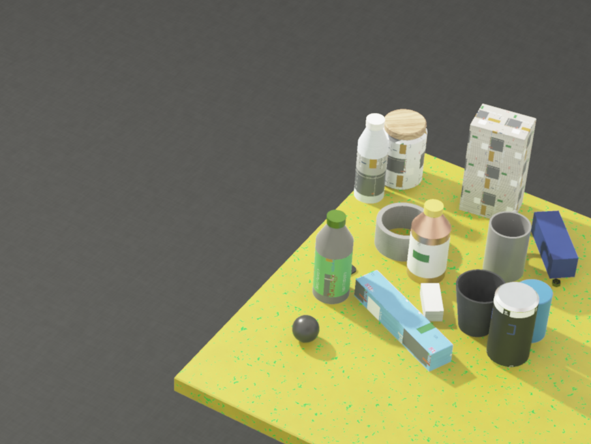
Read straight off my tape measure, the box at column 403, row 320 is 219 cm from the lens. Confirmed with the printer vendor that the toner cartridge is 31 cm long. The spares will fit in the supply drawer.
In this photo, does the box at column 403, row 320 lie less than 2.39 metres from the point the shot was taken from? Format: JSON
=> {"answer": true}
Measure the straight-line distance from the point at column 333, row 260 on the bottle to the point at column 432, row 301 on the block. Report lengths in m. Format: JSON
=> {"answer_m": 0.15}
